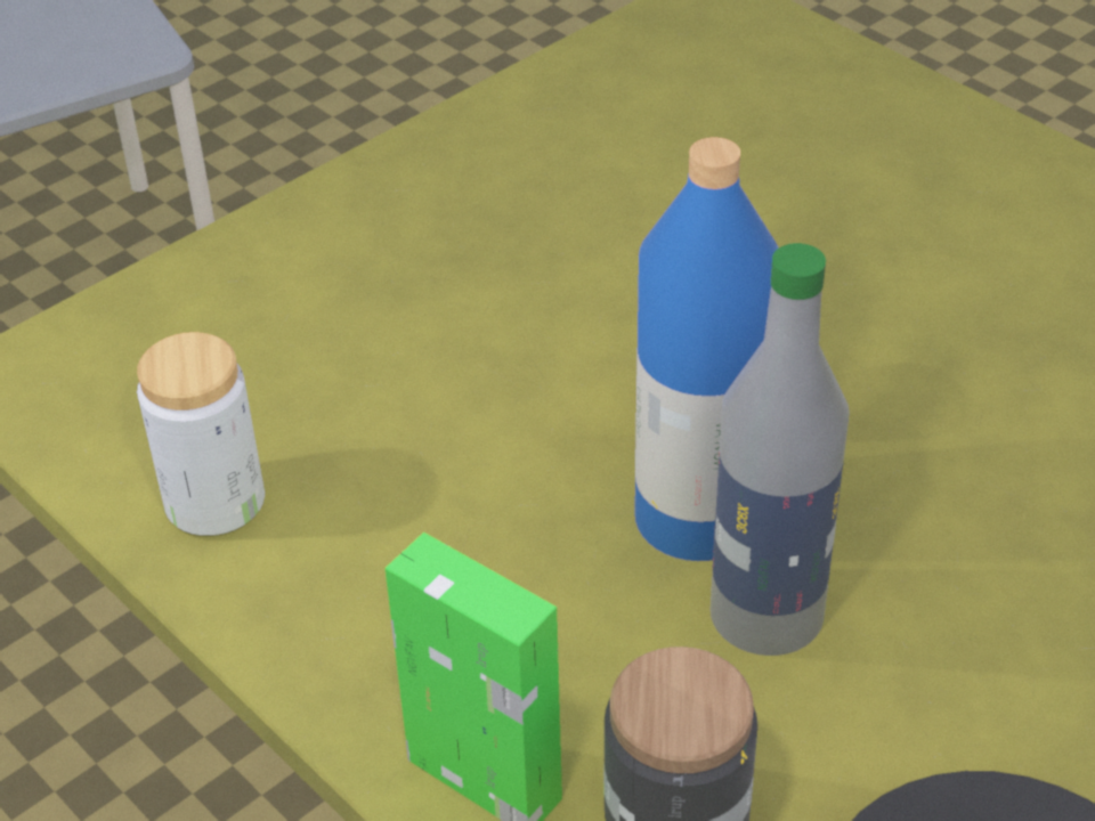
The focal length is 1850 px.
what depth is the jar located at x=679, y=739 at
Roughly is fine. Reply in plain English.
Looks like 103 centimetres.
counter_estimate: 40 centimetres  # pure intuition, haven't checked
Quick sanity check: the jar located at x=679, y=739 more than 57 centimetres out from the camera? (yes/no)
yes
